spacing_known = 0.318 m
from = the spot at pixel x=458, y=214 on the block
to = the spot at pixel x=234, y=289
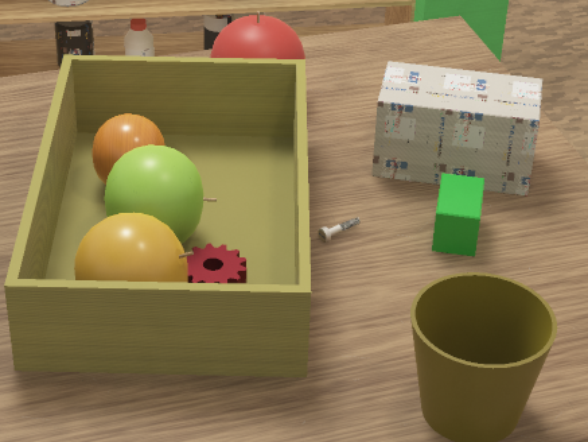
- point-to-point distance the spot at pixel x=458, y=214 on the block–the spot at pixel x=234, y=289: 0.318 m.
